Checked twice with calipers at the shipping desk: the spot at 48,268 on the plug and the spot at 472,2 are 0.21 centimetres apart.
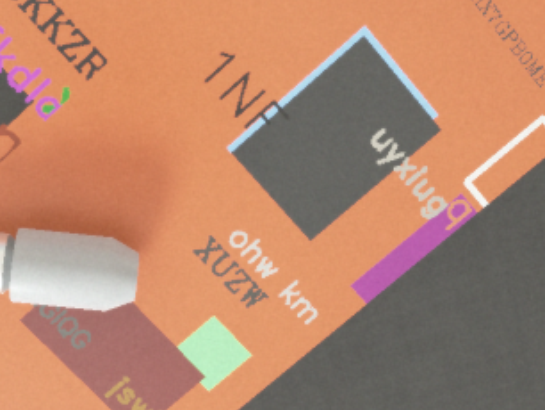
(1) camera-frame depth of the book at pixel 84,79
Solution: about 21.3 centimetres
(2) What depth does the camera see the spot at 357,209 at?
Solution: about 23.2 centimetres
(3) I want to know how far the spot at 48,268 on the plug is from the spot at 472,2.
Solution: About 12.4 centimetres, going by the photo. Is 0.21 centimetres a typo?
